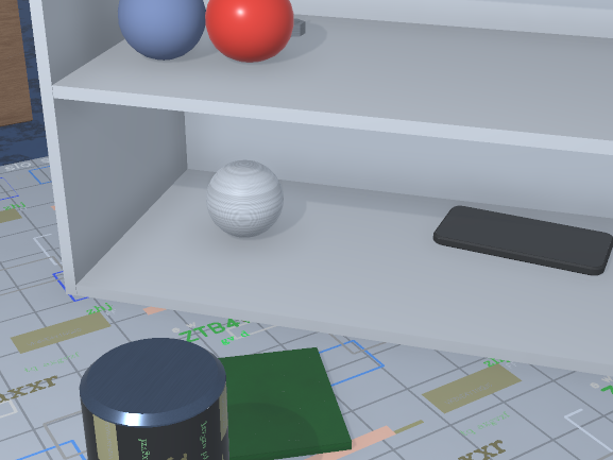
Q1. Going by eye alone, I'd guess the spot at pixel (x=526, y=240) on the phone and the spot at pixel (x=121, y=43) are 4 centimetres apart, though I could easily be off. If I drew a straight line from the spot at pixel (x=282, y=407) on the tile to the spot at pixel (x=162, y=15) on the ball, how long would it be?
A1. 29.6 centimetres.

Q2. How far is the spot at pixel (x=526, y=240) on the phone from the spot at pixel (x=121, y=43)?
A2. 37.6 centimetres.

